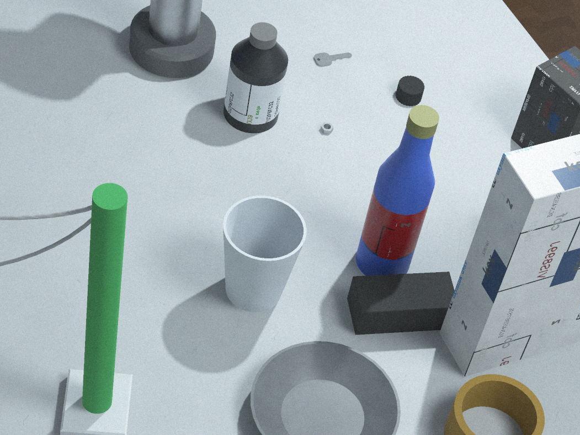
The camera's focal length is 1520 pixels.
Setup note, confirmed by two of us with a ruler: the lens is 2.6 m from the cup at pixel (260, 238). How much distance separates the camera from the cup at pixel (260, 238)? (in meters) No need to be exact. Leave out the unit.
2.6
